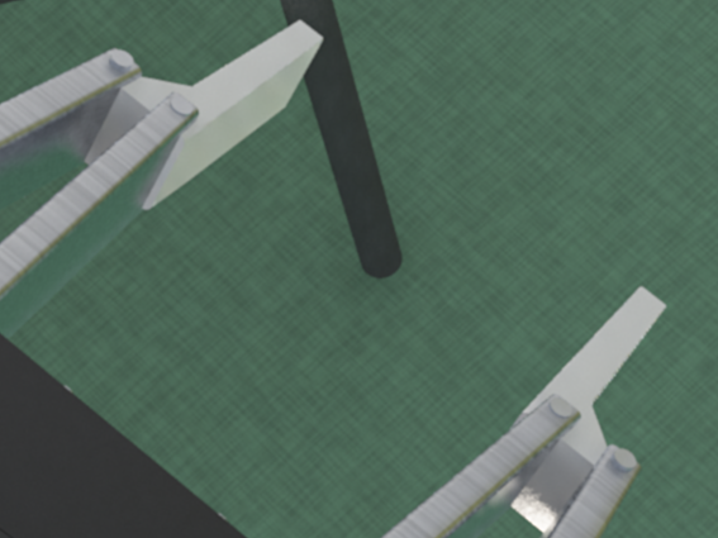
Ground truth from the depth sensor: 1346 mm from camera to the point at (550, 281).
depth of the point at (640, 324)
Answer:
Depth: 407 mm.
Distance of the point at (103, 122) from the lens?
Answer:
It's 398 mm away.
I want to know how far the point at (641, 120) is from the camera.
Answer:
The camera is 1376 mm from the point at (641, 120).
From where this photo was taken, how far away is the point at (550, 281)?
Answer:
The camera is 1346 mm from the point at (550, 281).
